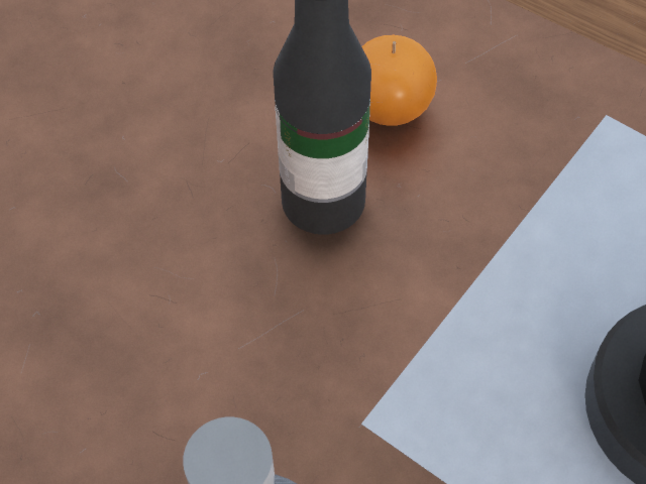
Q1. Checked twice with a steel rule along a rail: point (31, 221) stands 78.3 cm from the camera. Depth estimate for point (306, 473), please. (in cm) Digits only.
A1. 68.3

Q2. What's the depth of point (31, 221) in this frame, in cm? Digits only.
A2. 78.3

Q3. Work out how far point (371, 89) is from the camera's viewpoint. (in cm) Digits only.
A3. 78.3

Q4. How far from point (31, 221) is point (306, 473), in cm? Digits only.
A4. 27

